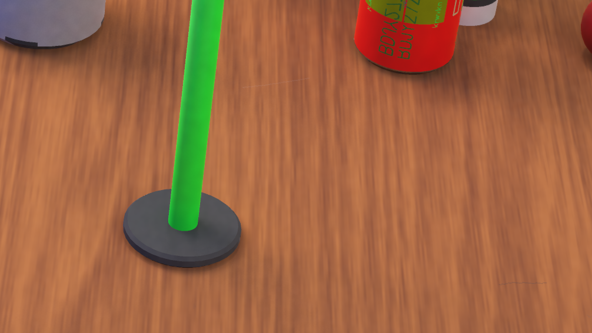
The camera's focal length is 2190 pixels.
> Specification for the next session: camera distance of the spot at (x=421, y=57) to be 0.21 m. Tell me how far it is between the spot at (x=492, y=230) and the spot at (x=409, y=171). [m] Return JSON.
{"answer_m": 0.07}
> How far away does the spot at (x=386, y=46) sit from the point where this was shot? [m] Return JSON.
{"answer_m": 1.4}
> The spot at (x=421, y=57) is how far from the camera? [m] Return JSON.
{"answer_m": 1.4}
